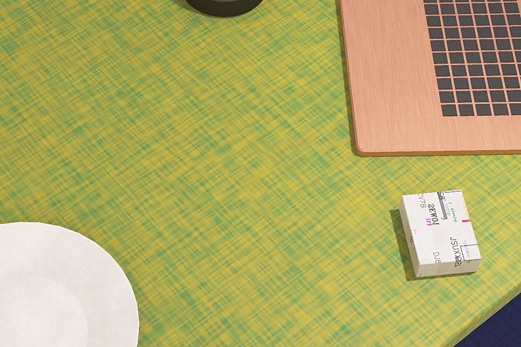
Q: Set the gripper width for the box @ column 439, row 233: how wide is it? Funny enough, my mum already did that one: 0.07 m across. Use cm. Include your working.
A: Actual size = 7.0 cm (given)
There's nothing to calculate: the width is 7.0 cm.
